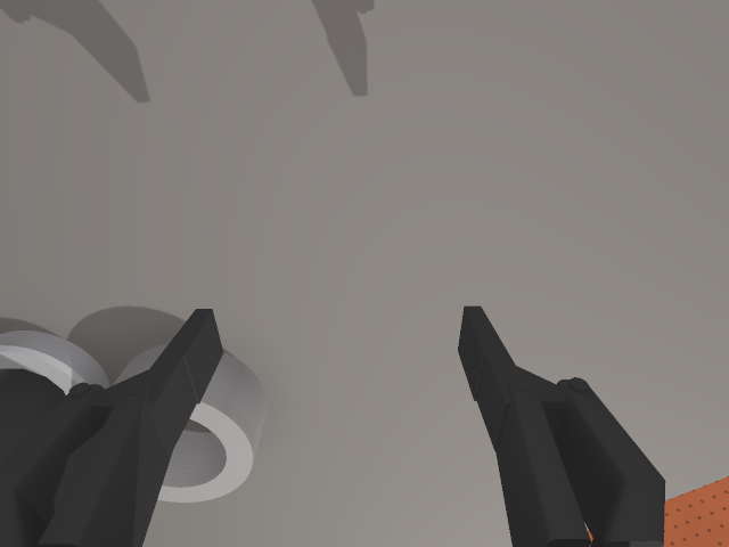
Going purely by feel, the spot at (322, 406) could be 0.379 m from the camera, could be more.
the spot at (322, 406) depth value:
0.307 m
